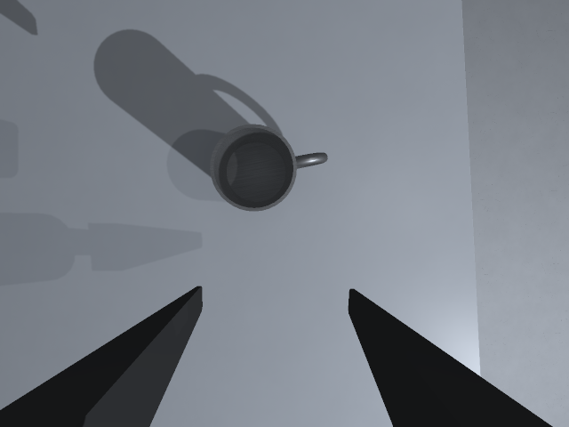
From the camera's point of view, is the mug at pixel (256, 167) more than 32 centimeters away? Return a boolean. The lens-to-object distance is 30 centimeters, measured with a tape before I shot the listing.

false

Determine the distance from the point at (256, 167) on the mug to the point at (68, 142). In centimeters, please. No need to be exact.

It comes to 19 centimeters.

